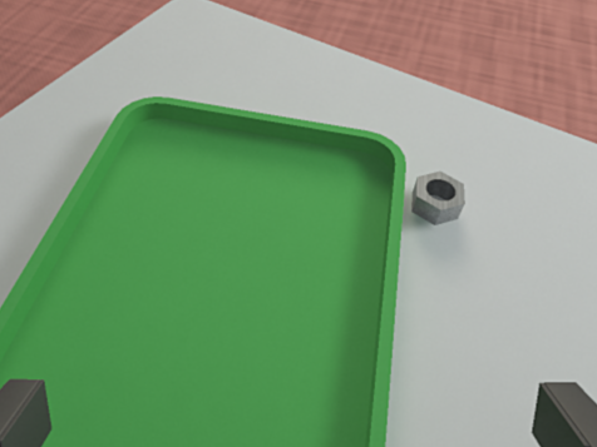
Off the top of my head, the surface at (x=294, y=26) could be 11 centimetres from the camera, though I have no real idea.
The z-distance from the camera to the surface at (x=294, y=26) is 32.5 centimetres.
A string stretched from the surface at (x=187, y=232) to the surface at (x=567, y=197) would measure 16.4 centimetres.
